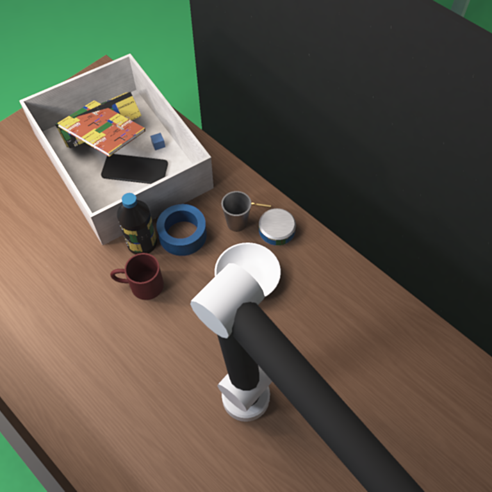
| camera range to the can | 1.35 meters. |
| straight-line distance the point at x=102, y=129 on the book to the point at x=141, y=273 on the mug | 0.37 meters. |
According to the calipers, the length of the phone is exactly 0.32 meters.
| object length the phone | 0.32 meters. |
